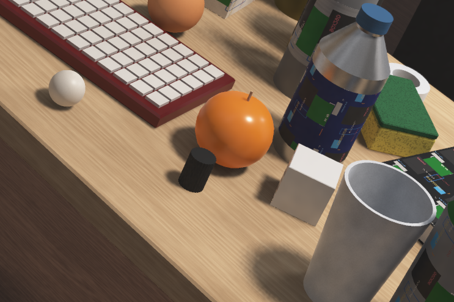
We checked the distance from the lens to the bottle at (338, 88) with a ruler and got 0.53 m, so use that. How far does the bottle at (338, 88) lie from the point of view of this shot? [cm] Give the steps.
Distance from the camera ≈ 53.0 cm, as given
There's nothing to calculate: the depth is 53.0 cm.
